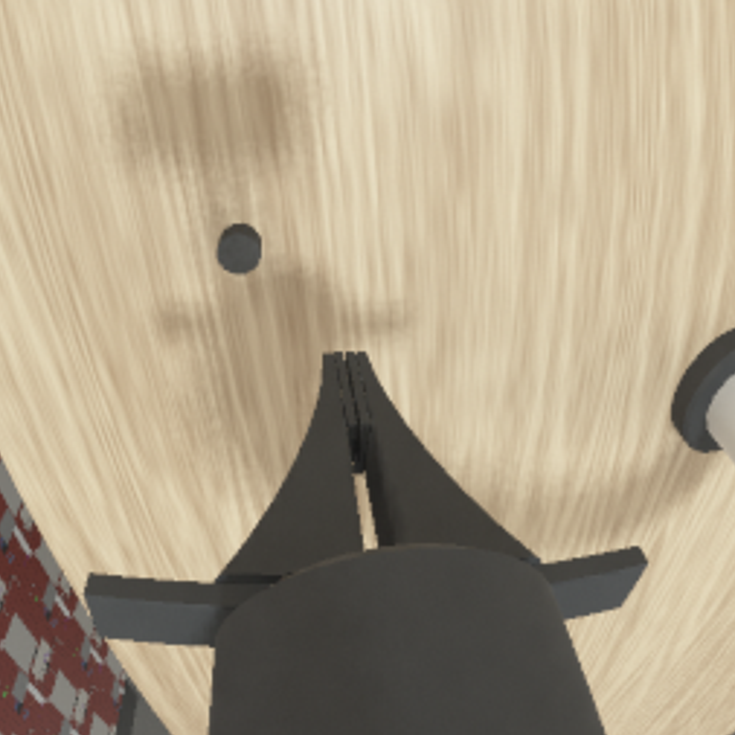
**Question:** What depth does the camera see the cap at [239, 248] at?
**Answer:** It's roughly 10.1 in from the lens.

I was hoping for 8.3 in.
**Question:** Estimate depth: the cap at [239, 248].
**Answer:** 10.1 in.

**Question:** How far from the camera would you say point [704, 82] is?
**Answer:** I'd say 10 in.

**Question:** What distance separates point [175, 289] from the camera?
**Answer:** It's about 11 in away.

